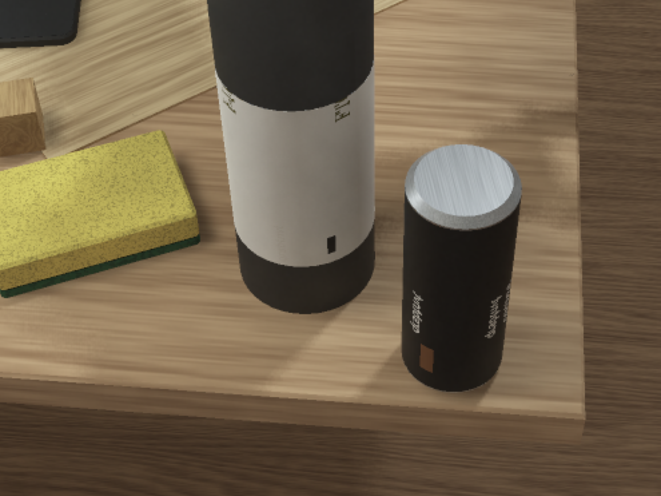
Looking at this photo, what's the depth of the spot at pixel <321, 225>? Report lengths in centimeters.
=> 65.7 centimetres.
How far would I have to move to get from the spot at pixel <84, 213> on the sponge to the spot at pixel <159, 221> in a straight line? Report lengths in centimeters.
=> 4.3 centimetres.
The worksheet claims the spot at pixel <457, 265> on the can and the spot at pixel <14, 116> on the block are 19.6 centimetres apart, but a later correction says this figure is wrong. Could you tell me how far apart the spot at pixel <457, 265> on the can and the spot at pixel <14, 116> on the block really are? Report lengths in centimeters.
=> 31.4 centimetres.
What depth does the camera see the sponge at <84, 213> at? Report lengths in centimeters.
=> 72.7 centimetres.
